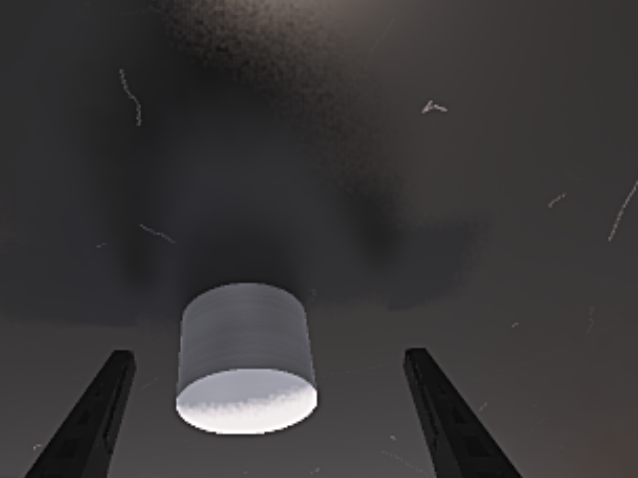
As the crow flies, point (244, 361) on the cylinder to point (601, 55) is 11 cm.
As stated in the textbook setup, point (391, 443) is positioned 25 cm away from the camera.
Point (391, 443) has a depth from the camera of 25 cm.
